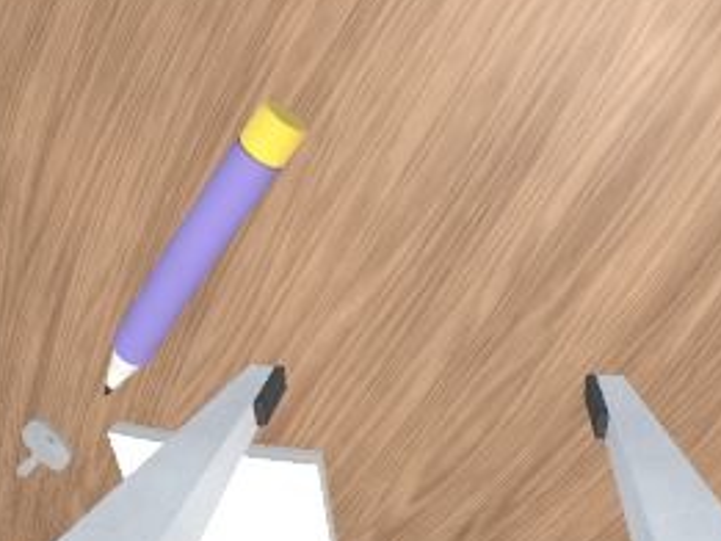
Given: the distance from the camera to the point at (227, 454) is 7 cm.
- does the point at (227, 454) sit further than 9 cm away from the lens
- No
